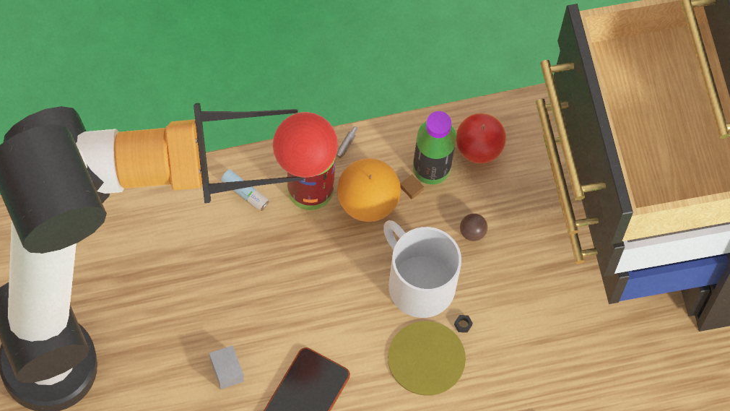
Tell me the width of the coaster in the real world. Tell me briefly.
Around 0.09 m, I'd say.

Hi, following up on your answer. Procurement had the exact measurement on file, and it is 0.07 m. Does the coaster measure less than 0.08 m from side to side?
yes

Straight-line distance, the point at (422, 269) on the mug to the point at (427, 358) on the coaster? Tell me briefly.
0.09 m

